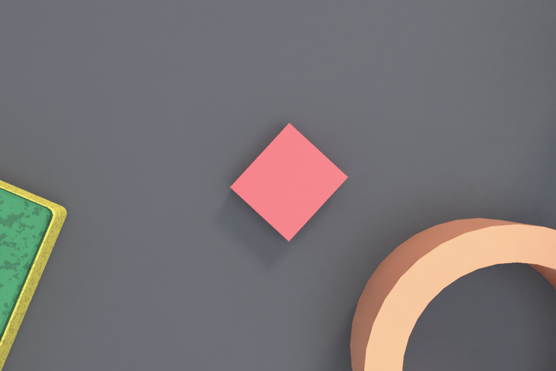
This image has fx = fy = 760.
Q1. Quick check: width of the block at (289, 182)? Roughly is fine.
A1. 3 centimeters

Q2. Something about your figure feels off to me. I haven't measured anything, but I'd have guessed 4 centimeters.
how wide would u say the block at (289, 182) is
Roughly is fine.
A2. 3 centimeters

